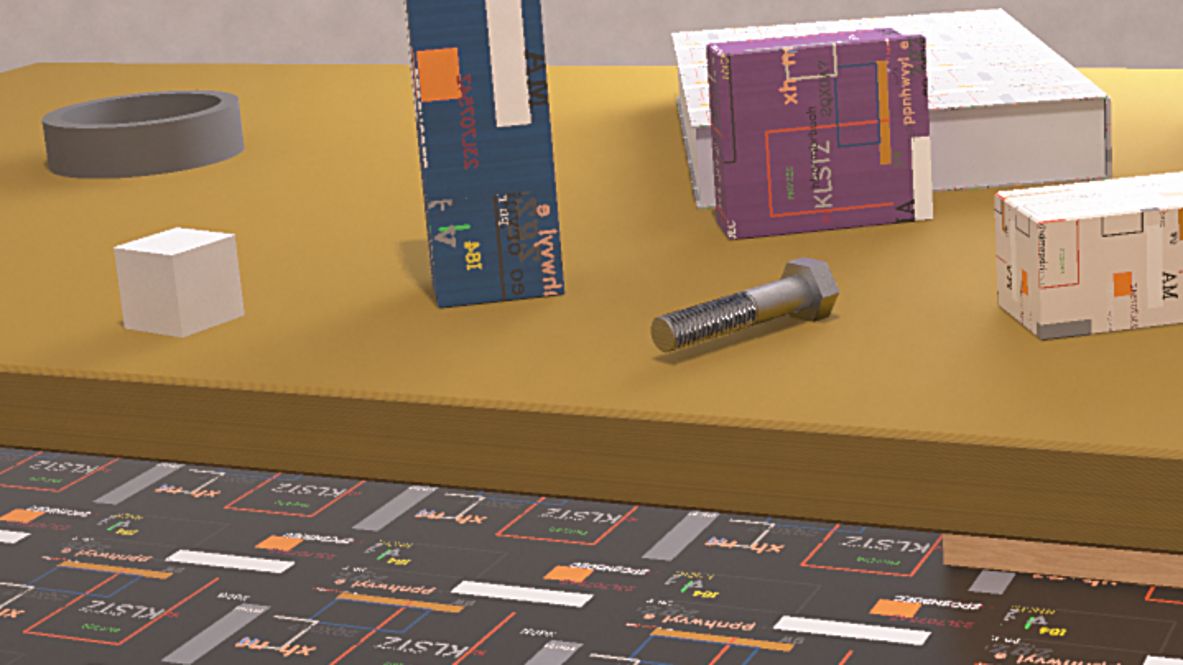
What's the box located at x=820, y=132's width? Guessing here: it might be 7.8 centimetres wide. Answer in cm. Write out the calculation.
Depth ≈ 83.5 cm
Edges: (713, 142), (929, 122)
Size in pixels = √((929 - 713)² + (142 - 122)²) = 217 px
Focal length ≈ 2230 px
Physical size = depth · size in pixels / focal length = 83.5 · 217 / 2230 = 8.1 cm
